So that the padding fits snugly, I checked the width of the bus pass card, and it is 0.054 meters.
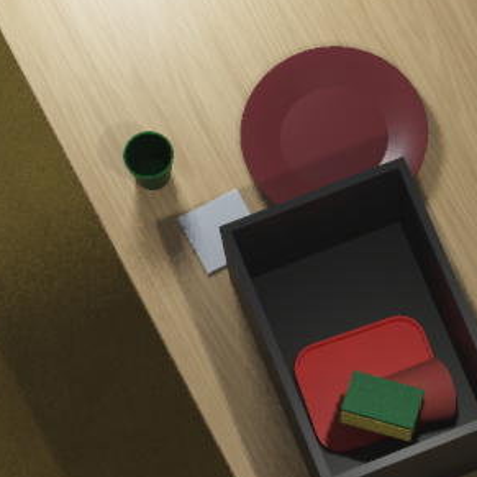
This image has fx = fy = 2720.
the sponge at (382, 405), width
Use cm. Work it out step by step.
Distance ≈ 354.9 cm
Endpoints: (375, 430), (388, 381)
Size in pixels = √((388 − 375)² + (430 − 381)²) = 51 px
Physical size = distance × size in pixels / focal length = 354.9 × 51 / 2720 = 6.7 cm
